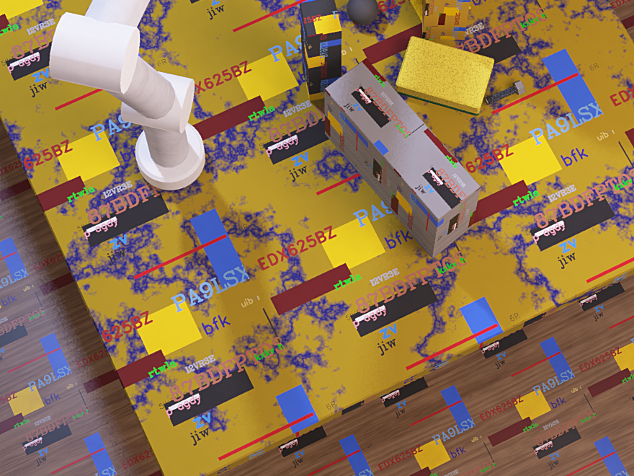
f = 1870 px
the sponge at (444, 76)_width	0.07 m
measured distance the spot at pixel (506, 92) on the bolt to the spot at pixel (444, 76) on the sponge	0.08 m
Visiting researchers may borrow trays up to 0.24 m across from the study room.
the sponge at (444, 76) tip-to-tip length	0.11 m
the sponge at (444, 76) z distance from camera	2.29 m
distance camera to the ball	2.31 m
